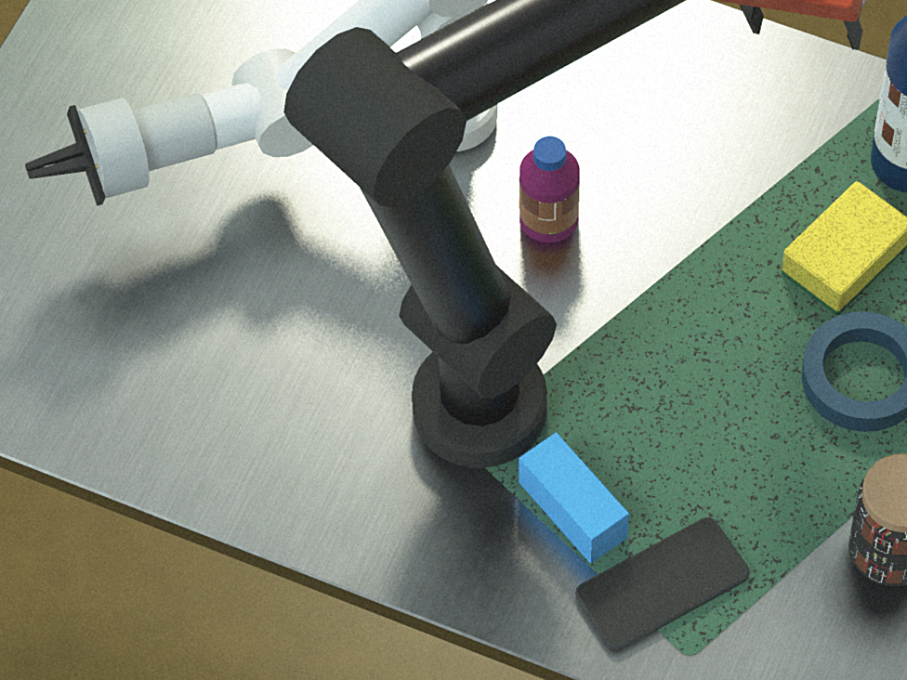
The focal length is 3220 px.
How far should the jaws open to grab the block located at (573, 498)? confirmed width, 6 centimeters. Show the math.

Real span = 6.0 cm (from the question)
There's nothing to calculate: the width is 6.0 cm.
